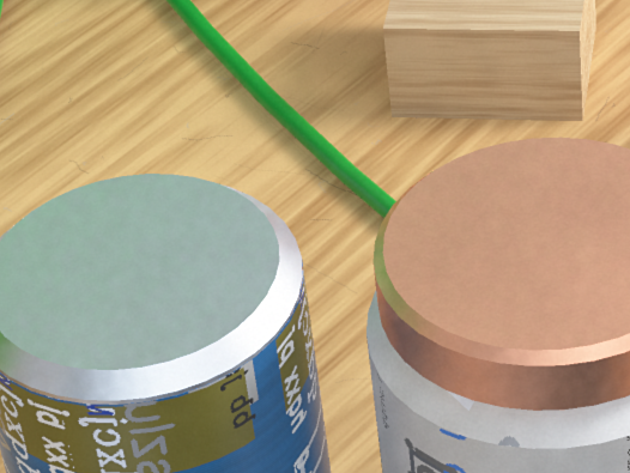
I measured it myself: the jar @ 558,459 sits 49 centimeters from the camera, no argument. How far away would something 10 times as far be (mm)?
4900 mm
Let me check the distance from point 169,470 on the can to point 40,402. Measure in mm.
30 mm
